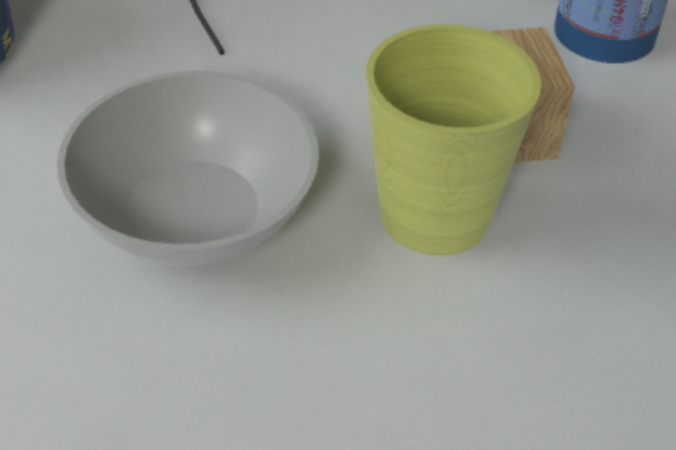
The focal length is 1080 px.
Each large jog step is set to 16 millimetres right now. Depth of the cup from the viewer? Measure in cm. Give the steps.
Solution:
Actual size ≈ 9.2 cm
Edge pixels: (392, 236), (473, 27)
Size in the image = √((473 − 392)² + (236 − 27)²) = 224 px
Distance from the camera = focal length × actual size ÷ size in the image = 1080 × 9.2 ÷ 224 = 44.4 cm
